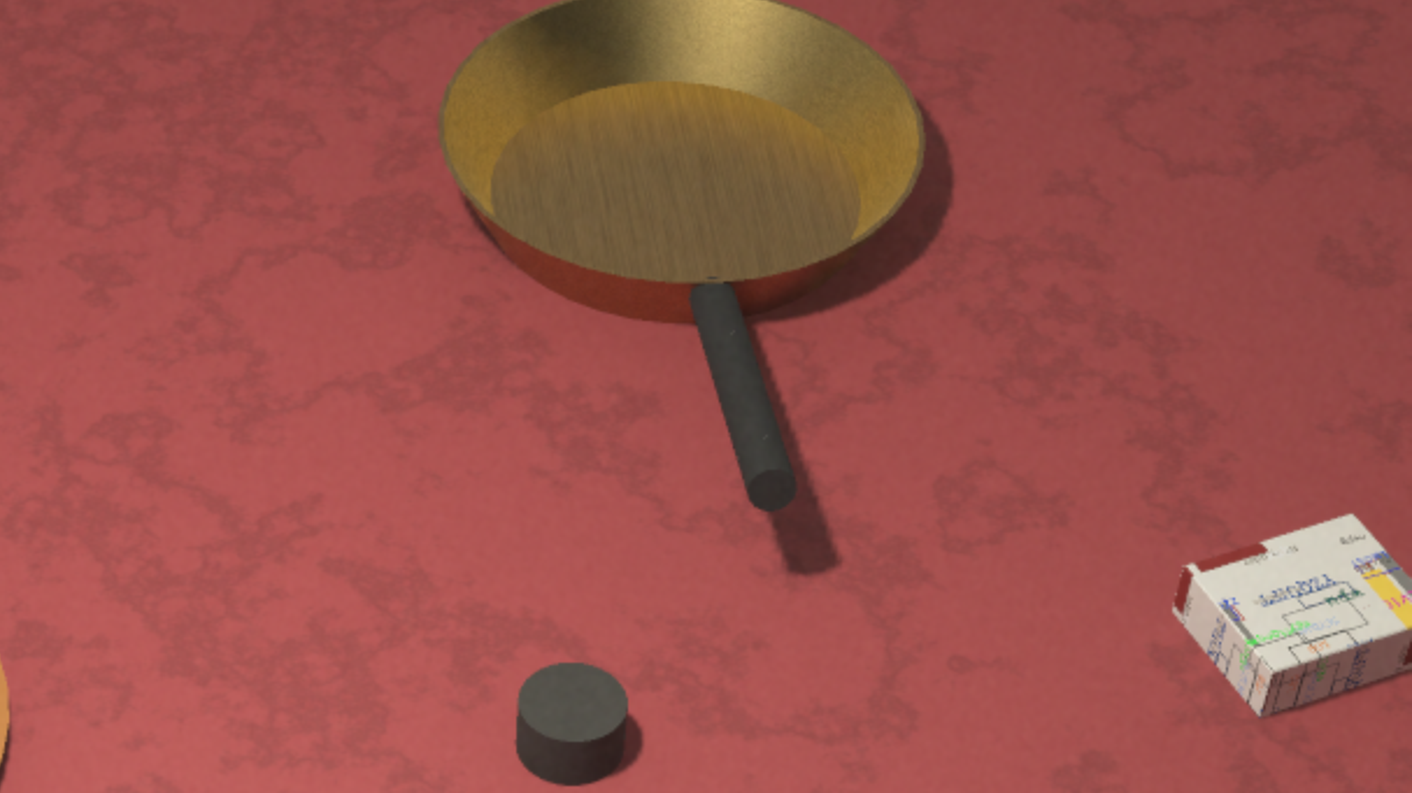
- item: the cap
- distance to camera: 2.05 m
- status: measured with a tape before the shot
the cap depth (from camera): 2.05 m
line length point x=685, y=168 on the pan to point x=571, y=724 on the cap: 0.58 m
